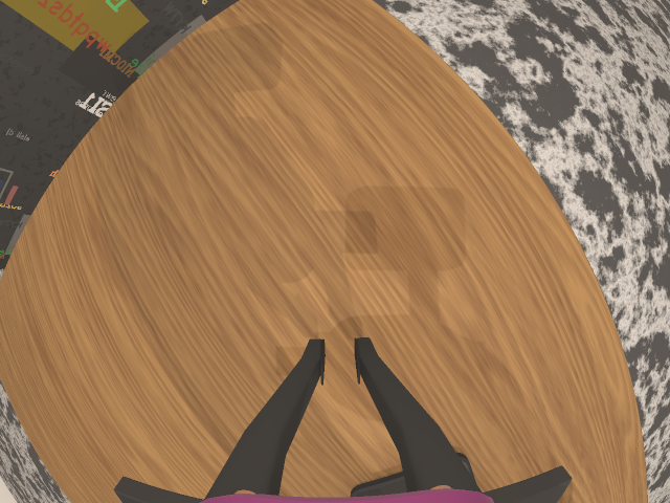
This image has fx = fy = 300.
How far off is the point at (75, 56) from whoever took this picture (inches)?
6.7
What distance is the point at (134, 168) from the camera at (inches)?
6.6
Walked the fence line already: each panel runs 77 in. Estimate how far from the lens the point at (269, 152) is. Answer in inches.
6.2
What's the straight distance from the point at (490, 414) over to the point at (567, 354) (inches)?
2.4
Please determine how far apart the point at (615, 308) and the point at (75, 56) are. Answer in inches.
53.5
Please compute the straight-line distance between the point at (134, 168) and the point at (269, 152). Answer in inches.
4
